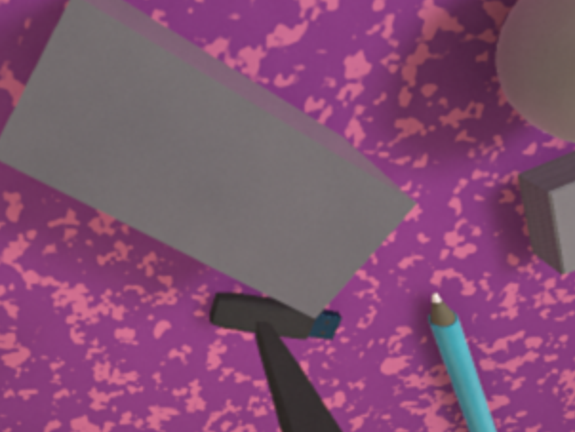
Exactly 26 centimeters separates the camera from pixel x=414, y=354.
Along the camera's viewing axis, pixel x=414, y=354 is 26 centimeters out.
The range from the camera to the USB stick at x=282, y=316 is 22 centimeters.
